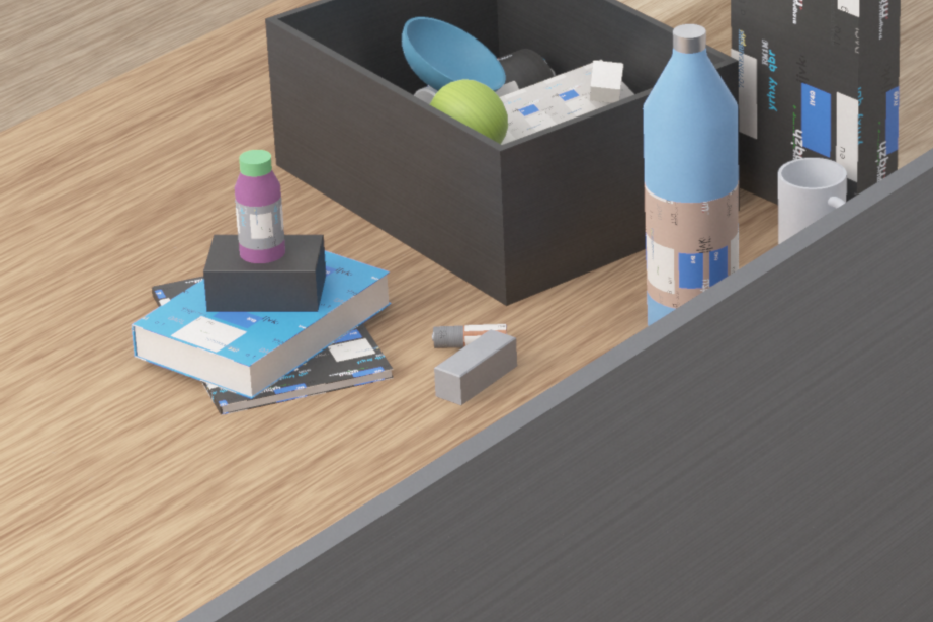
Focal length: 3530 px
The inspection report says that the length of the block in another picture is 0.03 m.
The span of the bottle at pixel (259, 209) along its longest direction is 0.11 m.
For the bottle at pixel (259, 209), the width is 0.04 m.
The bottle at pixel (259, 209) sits 3.32 m from the camera.
